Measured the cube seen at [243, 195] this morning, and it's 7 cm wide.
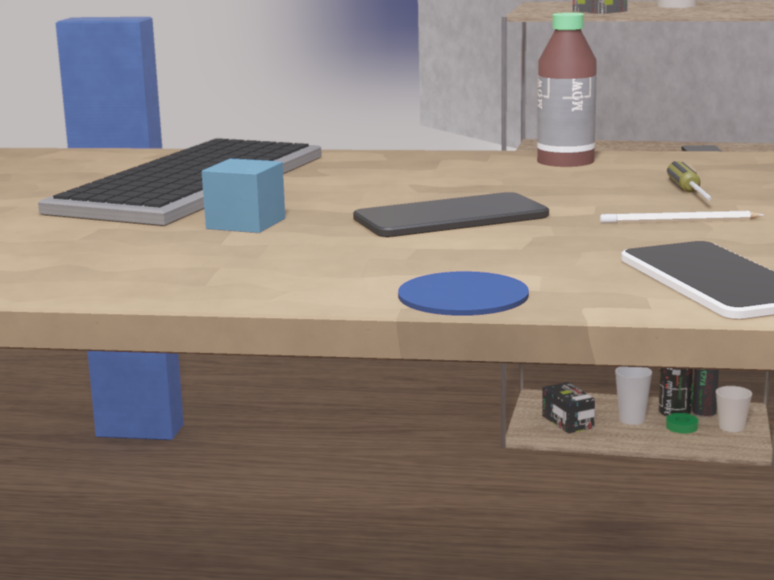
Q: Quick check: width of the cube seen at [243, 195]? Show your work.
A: Real size ≈ 7.0 cm (your figure)
No estimate is needed, so the answer is 7.0 cm.
